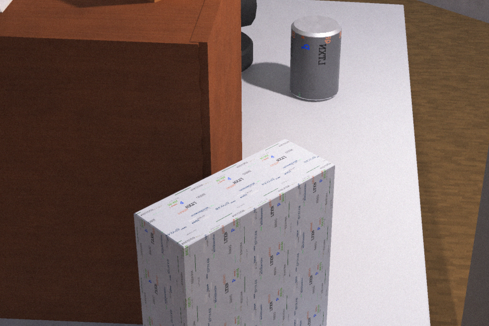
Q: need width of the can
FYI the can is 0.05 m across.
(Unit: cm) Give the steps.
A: Actual span ~ 5.0 cm (your figure)
There's nothing to calculate: the width is 5.0 cm.
